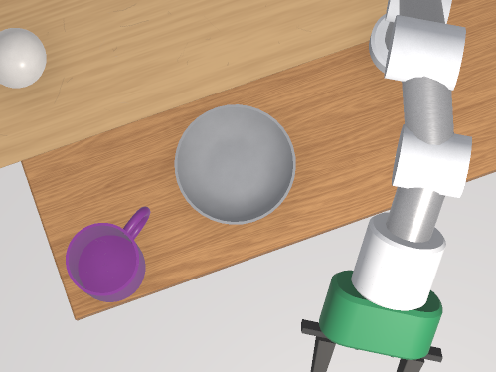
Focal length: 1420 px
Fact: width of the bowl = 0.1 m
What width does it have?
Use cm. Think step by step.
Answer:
Real span = 10.0 cm (given)
So the width is 10.0 cm.
